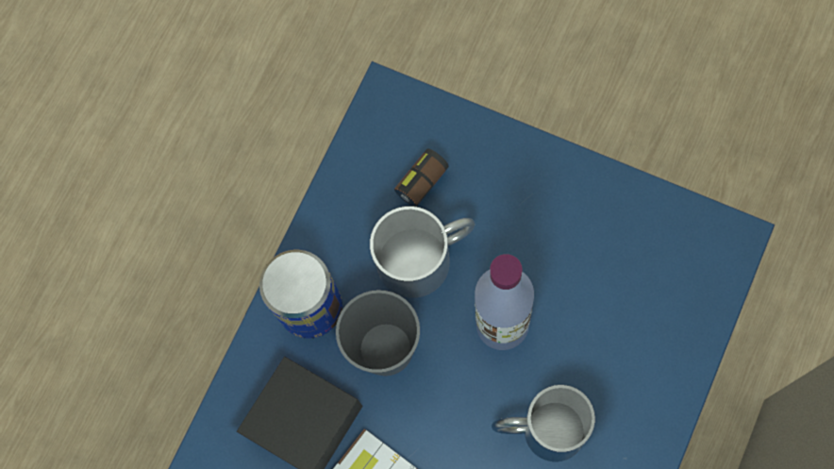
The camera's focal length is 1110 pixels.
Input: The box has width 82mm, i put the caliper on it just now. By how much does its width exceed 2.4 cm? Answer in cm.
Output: 5.8
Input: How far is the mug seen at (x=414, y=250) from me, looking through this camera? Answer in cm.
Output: 104.6
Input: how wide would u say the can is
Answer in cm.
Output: 5.8
